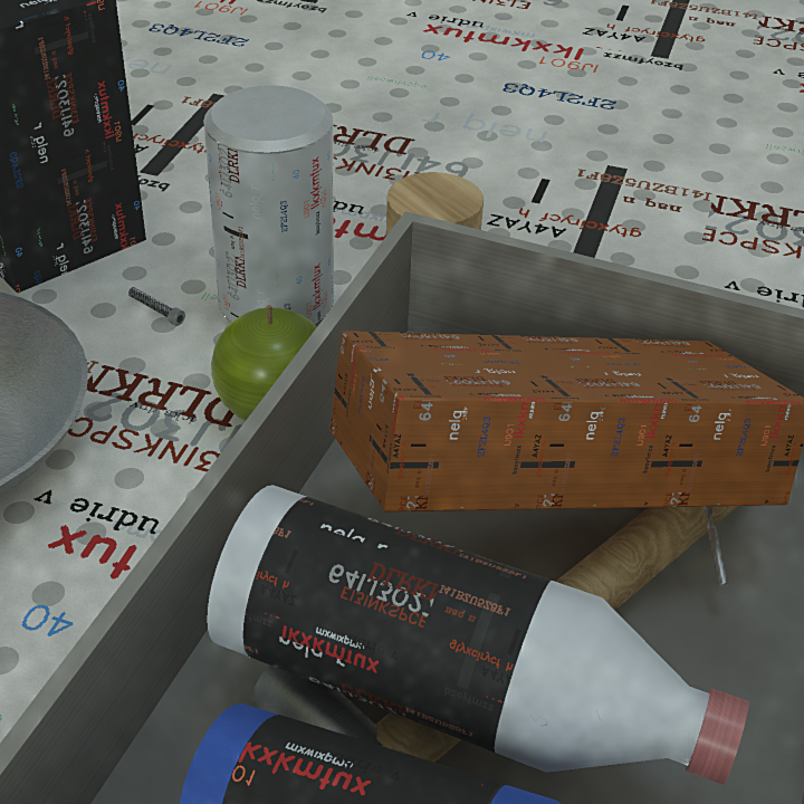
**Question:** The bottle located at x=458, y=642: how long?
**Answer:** 191mm.

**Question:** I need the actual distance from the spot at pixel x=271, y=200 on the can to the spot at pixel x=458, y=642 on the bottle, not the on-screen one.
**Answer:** 281mm.

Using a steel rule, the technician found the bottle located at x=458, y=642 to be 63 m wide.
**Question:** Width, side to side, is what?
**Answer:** I think there's been a mix-up: it looks like 63mm, not 63 m.

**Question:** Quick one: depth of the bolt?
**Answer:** 689mm.

